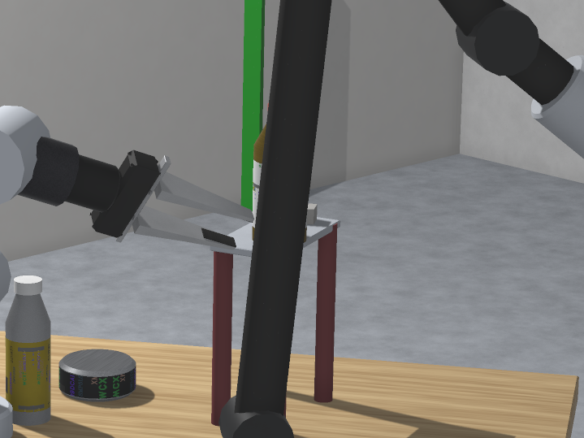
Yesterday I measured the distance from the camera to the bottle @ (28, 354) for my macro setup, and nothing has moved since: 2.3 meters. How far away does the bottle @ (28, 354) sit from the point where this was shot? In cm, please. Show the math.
Depth = 230.0 cm (as stated)
So the depth is 230.0 cm.
